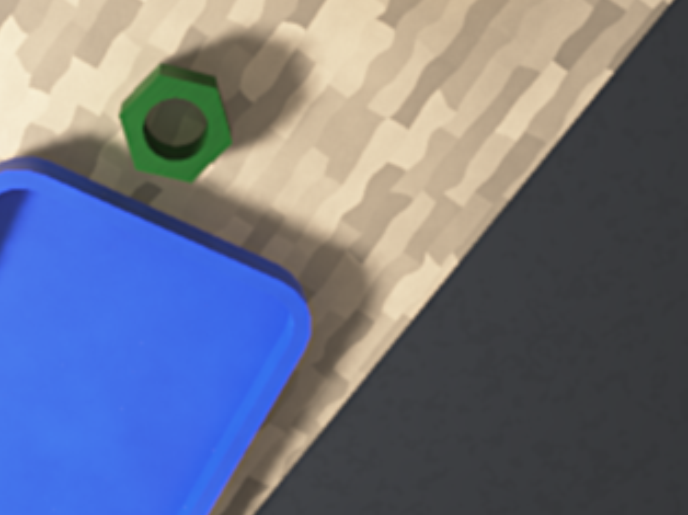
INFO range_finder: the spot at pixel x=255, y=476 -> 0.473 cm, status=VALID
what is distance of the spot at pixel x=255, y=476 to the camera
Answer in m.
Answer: About 0.473 metres, going by the photo. Is 0.473 cm a typo?
